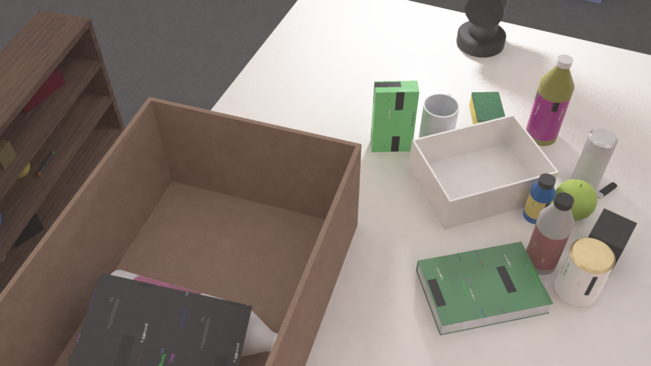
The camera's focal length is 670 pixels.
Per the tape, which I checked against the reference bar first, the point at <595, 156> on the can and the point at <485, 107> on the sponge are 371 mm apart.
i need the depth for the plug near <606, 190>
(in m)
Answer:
around 1.818 meters
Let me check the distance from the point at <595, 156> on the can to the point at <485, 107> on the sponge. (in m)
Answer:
0.371 meters
